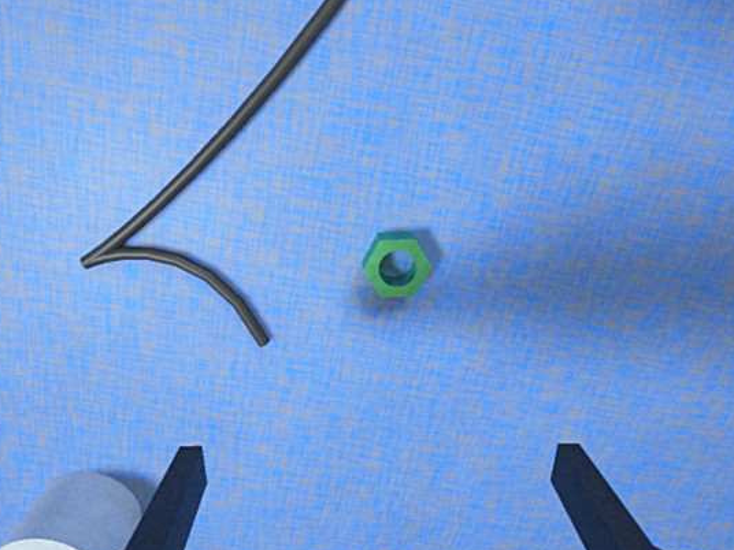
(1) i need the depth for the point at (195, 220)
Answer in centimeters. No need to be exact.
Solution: 21 centimeters.
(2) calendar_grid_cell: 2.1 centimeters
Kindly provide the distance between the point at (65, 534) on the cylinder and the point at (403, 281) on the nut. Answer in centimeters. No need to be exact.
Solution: 19 centimeters.
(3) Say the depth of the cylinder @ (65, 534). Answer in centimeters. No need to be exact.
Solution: 22 centimeters.
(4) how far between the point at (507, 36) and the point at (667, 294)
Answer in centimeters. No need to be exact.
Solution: 14 centimeters.
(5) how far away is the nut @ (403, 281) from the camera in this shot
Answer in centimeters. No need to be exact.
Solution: 22 centimeters.
